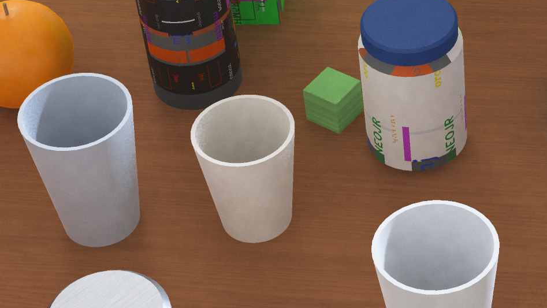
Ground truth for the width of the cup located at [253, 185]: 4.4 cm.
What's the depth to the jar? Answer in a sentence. It's 82.3 cm away.
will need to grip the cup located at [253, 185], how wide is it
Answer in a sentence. That's given as 4.4 cm.
